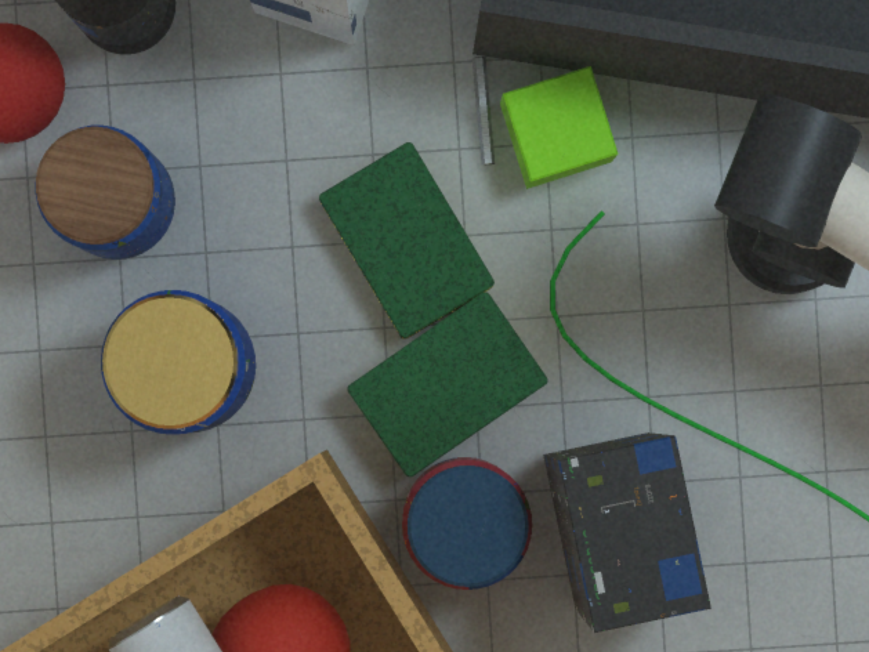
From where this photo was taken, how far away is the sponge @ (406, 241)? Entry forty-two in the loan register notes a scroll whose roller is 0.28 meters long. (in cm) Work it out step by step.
Actual span ≈ 6.4 cm
Edges: (359, 268), (453, 212)
Apparent span = √((453 − 359)² + (268 − 212)²) = 109 px
Focal length ≈ 2620 px
Distance from the camera = focal length × actual span ÷ apparent span = 2620 × 6.4 ÷ 109 = 153.8 cm
